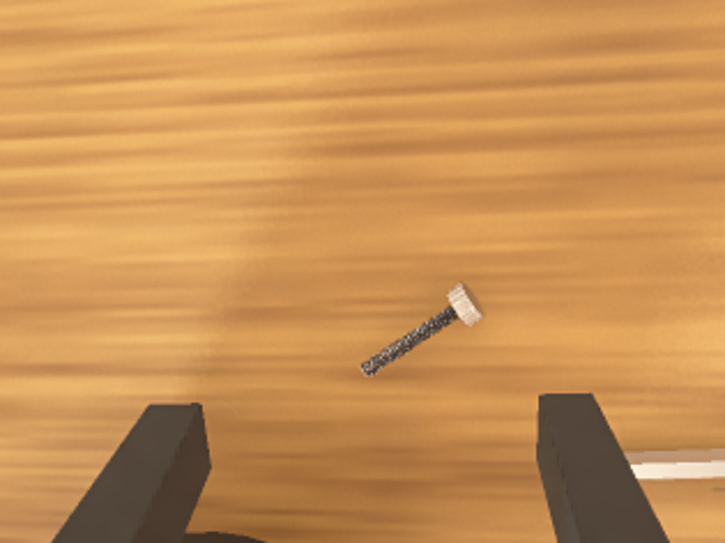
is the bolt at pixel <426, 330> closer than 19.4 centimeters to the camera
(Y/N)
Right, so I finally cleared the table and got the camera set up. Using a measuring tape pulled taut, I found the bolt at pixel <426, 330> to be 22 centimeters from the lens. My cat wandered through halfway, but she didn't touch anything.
N
